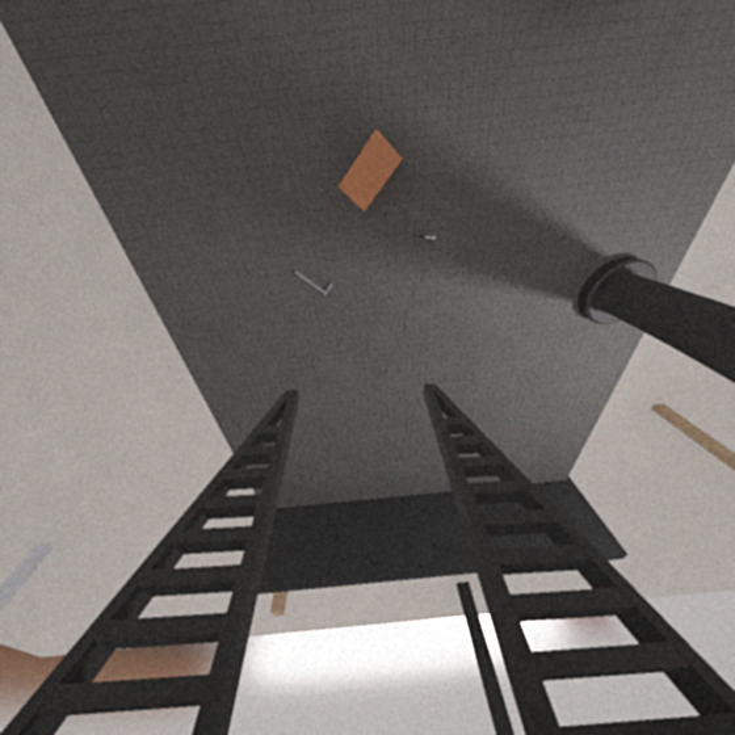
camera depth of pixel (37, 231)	36.2 inches
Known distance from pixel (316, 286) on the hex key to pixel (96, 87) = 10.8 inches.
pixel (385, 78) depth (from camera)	10.7 inches
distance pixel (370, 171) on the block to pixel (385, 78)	3.3 inches
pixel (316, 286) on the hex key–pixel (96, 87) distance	10.8 inches
